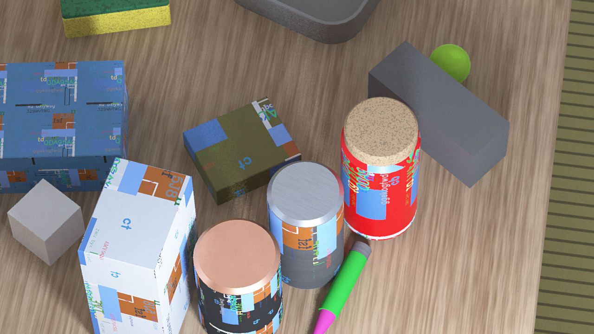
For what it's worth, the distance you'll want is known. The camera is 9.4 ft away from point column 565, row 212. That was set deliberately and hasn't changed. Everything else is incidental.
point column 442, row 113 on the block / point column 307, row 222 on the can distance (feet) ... 0.7
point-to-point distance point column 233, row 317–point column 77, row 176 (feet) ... 0.7
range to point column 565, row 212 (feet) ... 9.4
